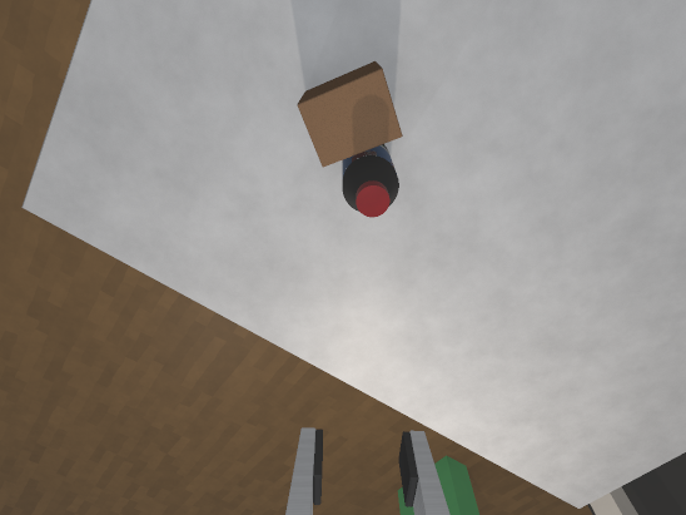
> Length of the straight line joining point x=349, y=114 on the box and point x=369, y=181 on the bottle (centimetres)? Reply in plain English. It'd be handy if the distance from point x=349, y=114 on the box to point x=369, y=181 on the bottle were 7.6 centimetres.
~6.1 centimetres
